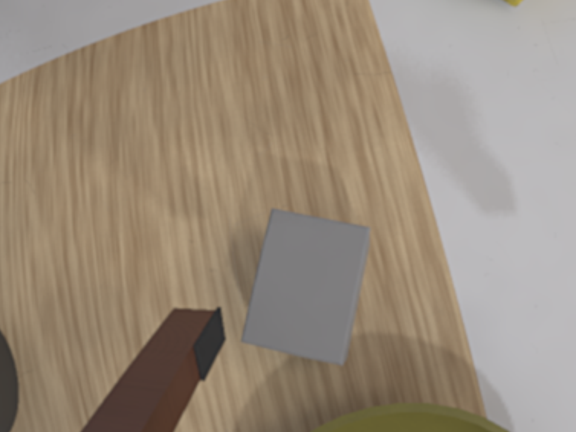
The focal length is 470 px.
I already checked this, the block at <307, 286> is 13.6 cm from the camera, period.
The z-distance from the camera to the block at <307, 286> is 13.6 cm.
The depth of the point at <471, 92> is 17.7 cm.
